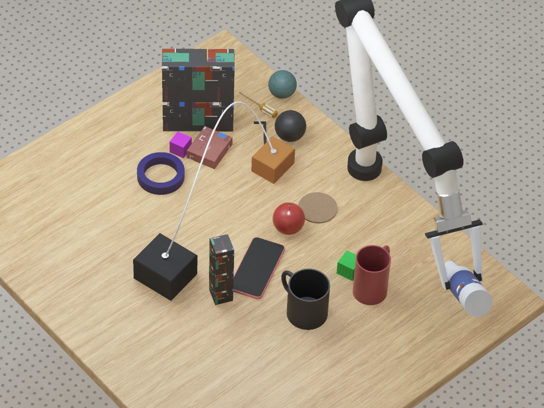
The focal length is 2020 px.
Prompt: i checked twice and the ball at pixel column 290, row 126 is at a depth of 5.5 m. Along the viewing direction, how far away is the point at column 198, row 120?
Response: Around 5.55 m.

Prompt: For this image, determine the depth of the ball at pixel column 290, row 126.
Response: 5.5 m.

